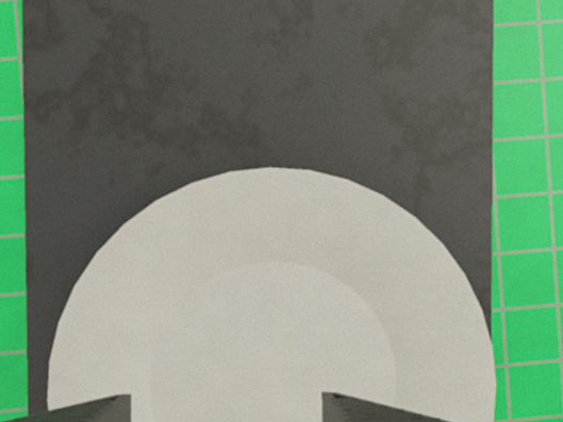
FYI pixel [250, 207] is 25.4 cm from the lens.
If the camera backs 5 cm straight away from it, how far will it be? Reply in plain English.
That comes to 30.4 cm.
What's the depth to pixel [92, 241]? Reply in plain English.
26 cm.
